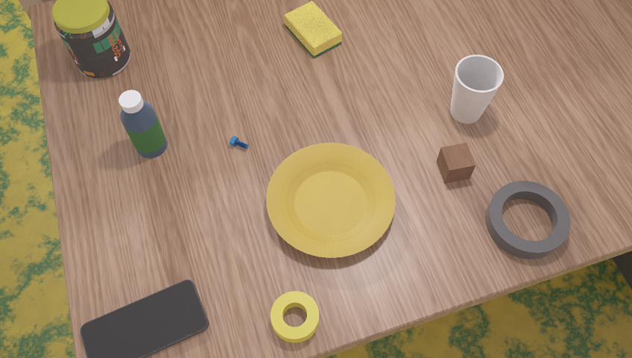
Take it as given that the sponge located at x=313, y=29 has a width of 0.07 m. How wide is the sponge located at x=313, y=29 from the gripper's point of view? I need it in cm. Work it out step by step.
True size ≈ 7.0 cm, as given
So the width is 7.0 cm.
